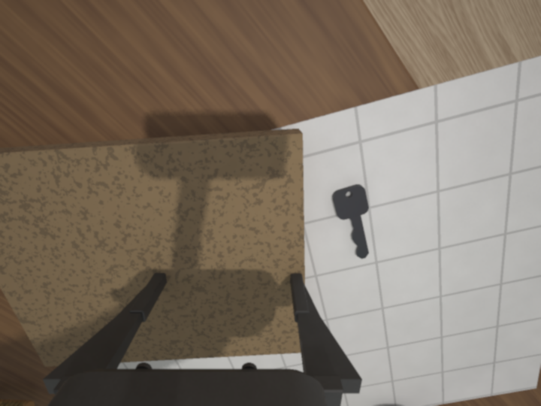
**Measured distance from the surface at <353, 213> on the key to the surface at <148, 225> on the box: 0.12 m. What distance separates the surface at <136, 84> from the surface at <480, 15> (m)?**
1.17 m

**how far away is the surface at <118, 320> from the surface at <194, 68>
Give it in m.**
0.13 m

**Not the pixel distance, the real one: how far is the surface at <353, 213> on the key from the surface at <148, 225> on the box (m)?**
0.12 m

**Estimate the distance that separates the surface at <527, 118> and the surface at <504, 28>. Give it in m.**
1.09 m

